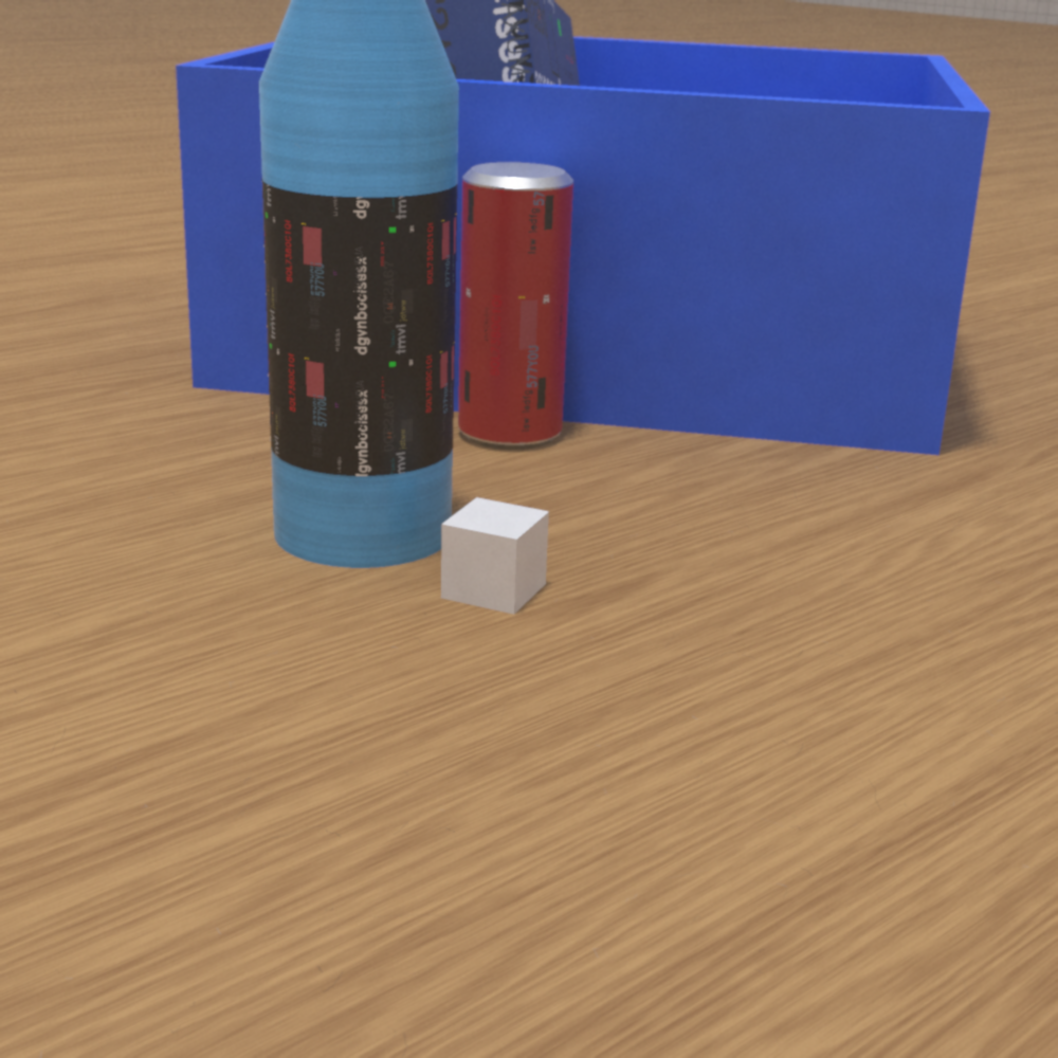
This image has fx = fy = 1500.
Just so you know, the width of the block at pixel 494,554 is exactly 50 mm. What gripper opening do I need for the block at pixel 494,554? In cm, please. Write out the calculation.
Physical size ≈ 5.0 cm (as stated)
So the width is 5.0 cm.
